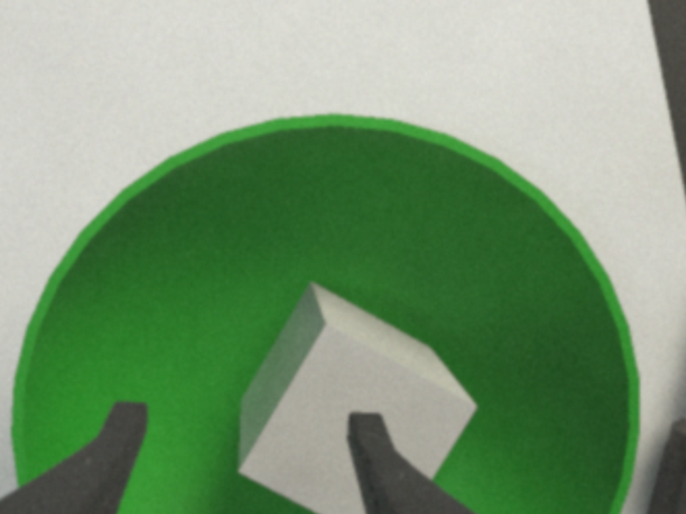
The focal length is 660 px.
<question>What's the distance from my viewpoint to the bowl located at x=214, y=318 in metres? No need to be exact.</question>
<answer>The distance from the camera to the bowl located at x=214, y=318 is 0.2 meters.</answer>
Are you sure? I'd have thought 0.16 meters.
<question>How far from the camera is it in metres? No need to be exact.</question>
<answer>The distance from the camera to the bowl located at x=214, y=318 is 0.2 meters.</answer>
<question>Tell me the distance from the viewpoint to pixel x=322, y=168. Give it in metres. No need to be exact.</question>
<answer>Pixel x=322, y=168 is at a depth of 0.18 meters.</answer>
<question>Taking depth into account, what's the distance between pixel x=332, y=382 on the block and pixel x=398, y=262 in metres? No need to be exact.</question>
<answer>A straight line from pixel x=332, y=382 on the block to pixel x=398, y=262 would be 0.05 meters long.</answer>
